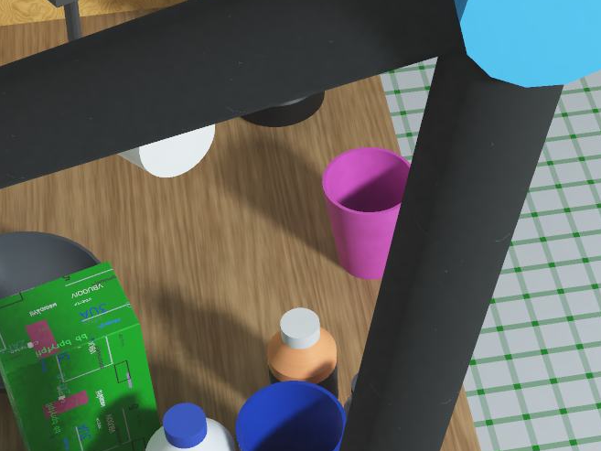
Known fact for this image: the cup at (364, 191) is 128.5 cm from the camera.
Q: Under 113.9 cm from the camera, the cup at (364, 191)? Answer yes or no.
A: no
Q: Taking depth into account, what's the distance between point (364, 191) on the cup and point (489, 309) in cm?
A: I get 111.1 cm.
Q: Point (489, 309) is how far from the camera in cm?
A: The depth is 235.4 cm.
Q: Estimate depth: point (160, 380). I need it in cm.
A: 121.9 cm.
